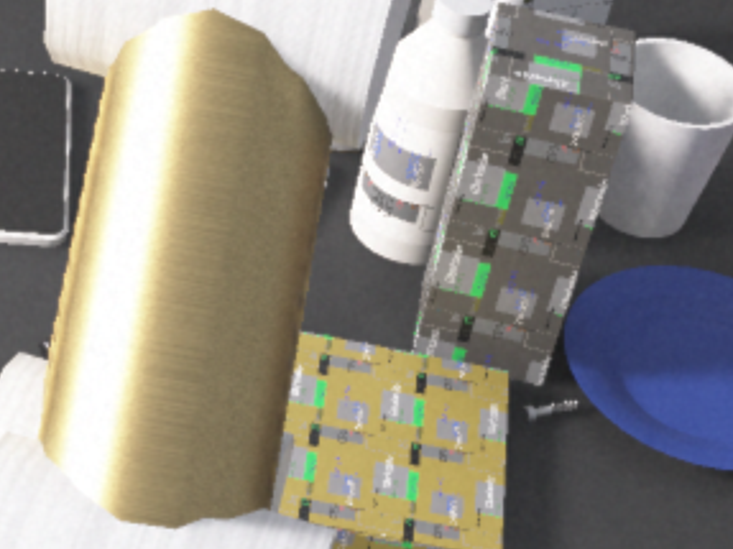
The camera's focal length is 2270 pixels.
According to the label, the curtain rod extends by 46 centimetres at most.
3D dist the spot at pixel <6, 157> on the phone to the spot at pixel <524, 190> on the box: 31.6 centimetres.
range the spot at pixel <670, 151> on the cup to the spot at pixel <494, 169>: 18.4 centimetres.
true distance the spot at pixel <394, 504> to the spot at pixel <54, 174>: 29.6 centimetres.
